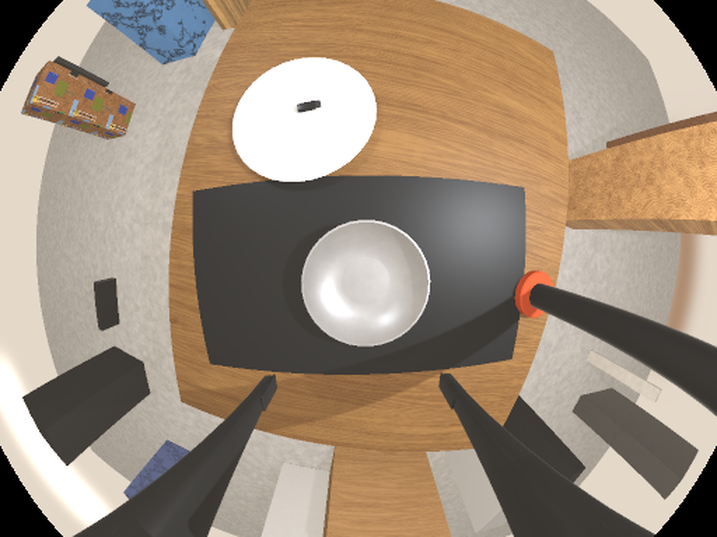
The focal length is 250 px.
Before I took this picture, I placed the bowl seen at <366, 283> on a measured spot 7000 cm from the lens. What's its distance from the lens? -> I think there's been a mix-up: it looks like 39 cm, not 7000 cm.
